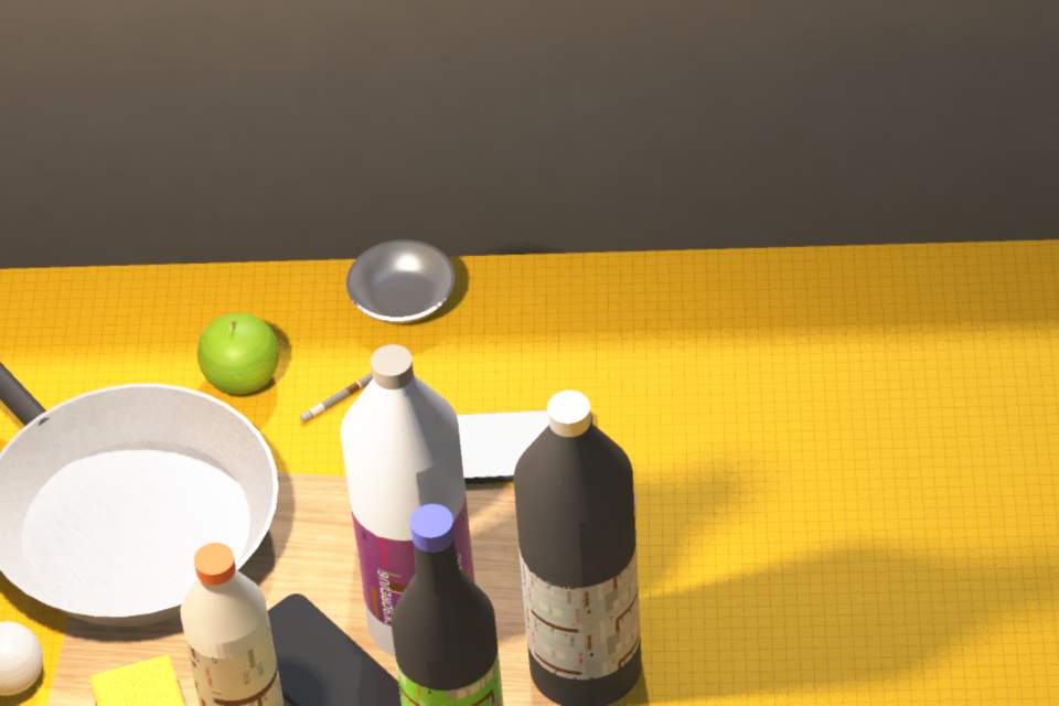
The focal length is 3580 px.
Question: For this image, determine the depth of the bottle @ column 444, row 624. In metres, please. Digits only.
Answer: 2.56

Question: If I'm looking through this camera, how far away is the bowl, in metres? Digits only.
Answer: 3.07

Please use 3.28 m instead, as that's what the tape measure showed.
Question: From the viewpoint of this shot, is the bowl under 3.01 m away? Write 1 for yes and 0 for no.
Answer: 0

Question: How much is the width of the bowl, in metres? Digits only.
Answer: 0.1

